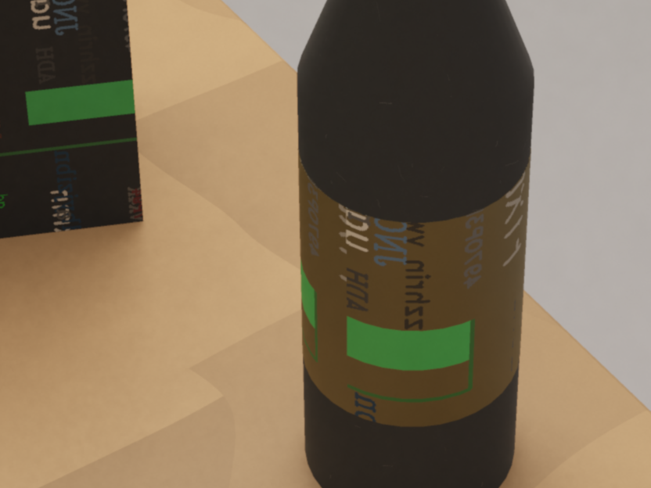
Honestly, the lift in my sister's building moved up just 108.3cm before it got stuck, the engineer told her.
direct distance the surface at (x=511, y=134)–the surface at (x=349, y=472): 12.6cm
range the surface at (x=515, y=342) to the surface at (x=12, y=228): 18.4cm
